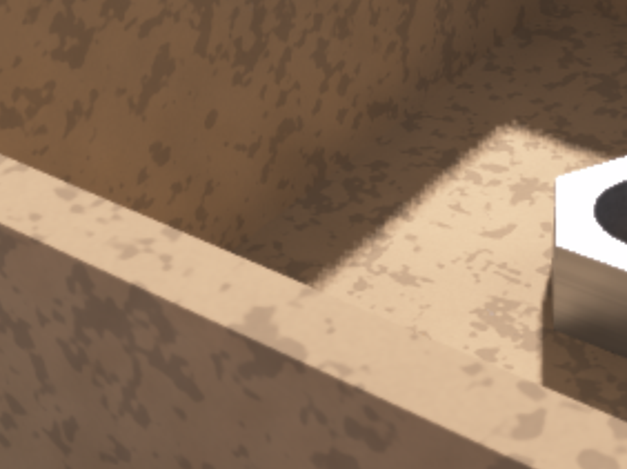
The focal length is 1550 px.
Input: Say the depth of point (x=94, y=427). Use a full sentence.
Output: The depth of point (x=94, y=427) is 16 cm.
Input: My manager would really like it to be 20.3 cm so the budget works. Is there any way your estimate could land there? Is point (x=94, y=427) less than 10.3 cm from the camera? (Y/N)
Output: N
